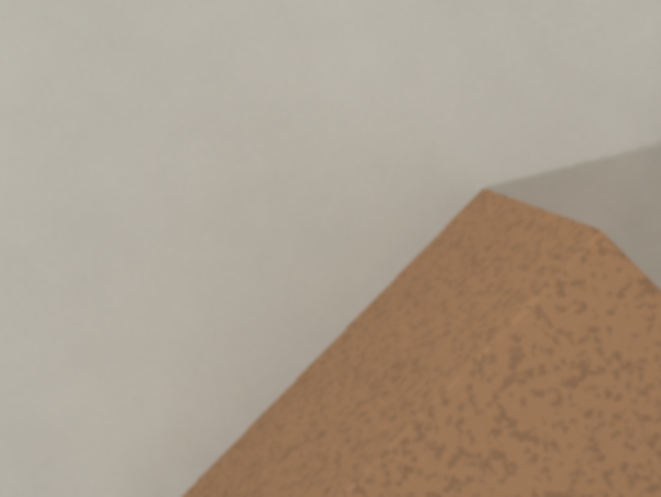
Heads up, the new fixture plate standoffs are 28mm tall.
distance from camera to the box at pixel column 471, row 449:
247mm
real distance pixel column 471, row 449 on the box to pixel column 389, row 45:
130mm
